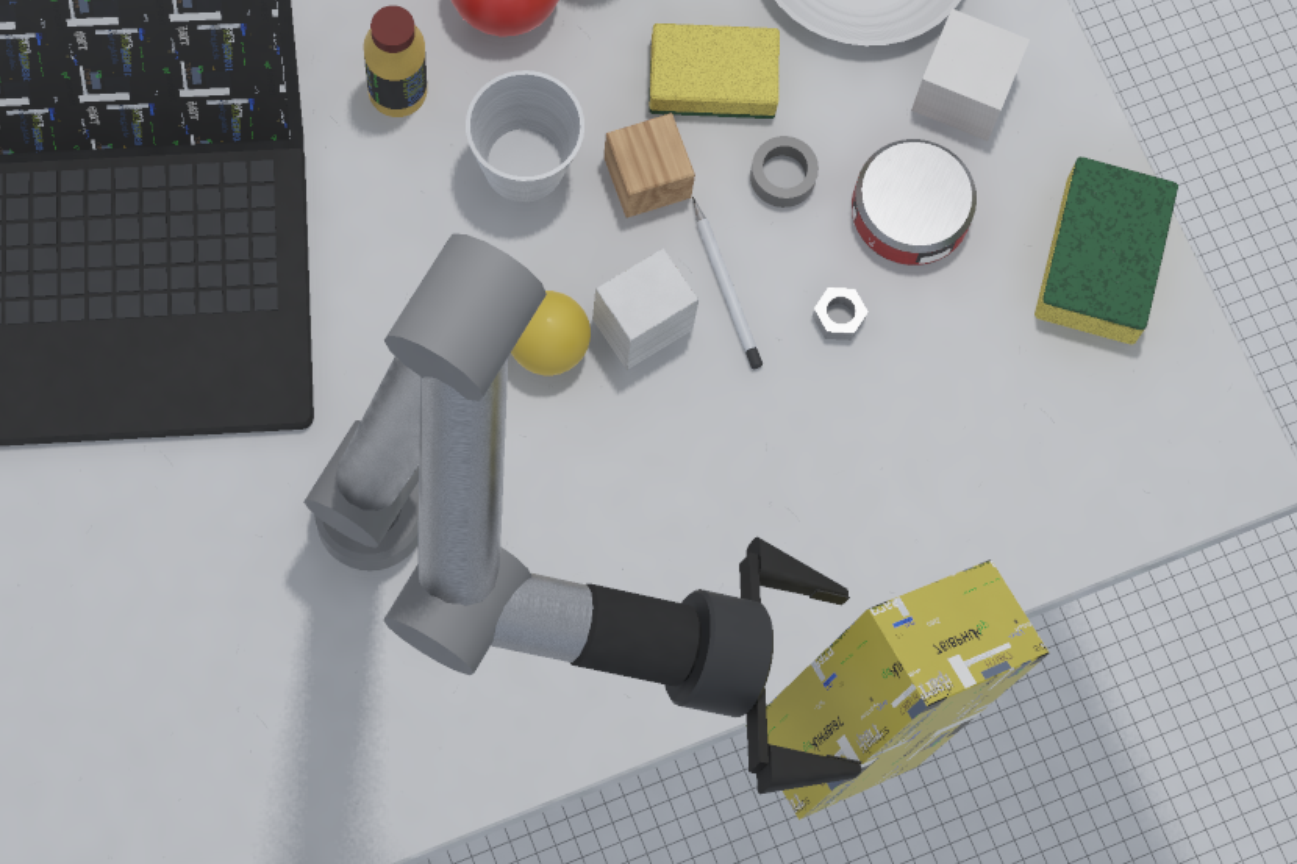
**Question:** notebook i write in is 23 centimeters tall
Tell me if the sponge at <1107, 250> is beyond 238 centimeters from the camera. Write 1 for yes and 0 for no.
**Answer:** 0

